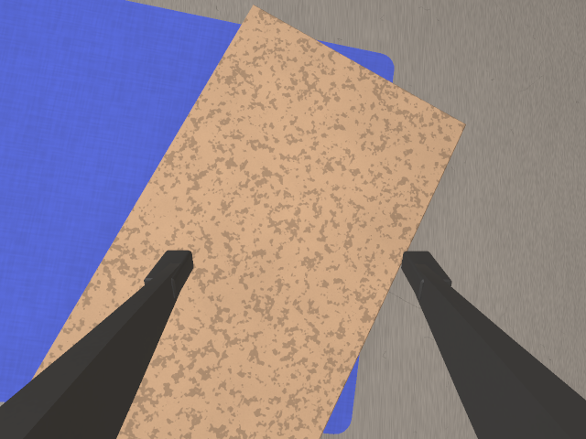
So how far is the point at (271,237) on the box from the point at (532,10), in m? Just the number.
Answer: 0.286
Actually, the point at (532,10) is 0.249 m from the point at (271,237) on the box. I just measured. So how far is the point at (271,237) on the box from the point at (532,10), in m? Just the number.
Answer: 0.249
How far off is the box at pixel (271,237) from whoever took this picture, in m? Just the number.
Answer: 0.162
